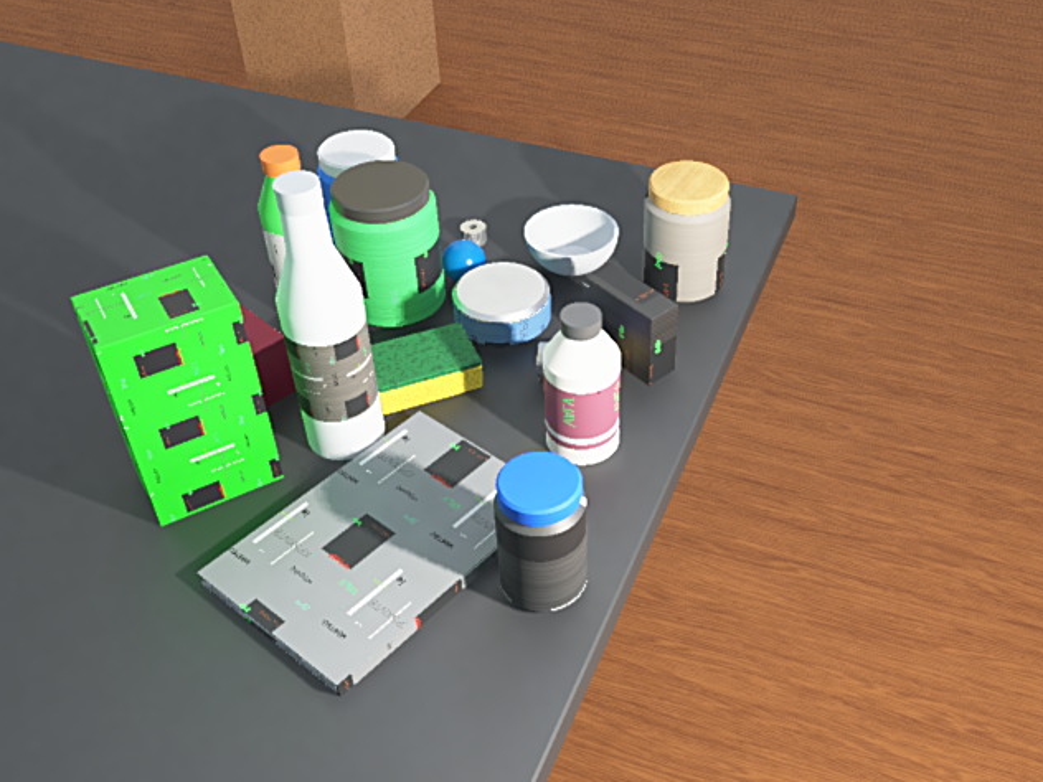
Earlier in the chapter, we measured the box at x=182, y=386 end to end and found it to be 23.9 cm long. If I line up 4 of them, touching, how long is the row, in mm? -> 956 mm
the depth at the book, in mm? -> 1097 mm
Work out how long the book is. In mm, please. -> 286 mm
